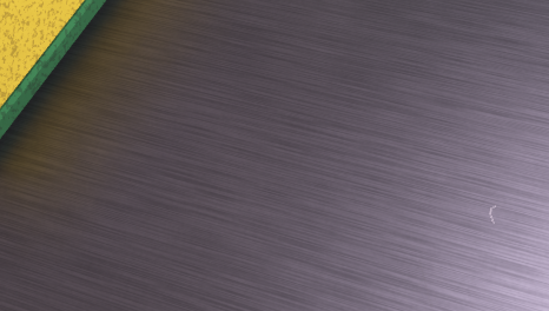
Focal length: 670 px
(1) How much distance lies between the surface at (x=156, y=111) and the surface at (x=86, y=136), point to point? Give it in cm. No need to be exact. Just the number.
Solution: 2
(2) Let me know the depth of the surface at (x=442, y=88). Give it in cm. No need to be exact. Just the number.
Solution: 16
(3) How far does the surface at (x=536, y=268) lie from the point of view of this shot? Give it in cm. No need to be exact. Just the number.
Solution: 14
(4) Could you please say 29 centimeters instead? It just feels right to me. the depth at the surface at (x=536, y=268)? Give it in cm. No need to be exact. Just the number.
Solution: 14
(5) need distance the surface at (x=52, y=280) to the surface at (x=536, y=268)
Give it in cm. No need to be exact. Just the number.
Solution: 10
